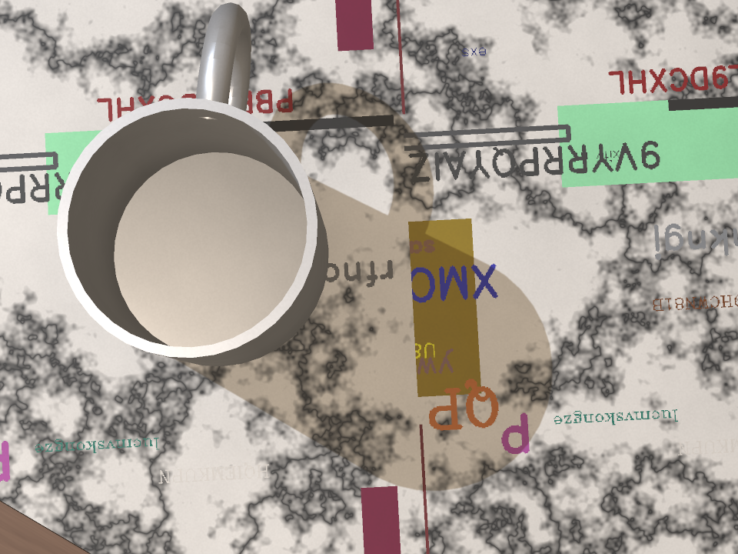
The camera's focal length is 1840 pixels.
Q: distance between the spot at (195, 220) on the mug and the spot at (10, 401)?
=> ~86 mm.
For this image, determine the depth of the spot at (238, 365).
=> ~615 mm.
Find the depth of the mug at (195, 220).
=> ~615 mm.
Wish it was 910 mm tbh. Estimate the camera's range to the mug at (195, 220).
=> ~615 mm.
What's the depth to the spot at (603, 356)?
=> ~614 mm.
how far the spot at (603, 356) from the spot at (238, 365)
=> ~122 mm.
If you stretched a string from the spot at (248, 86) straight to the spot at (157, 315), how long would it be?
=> ~82 mm.
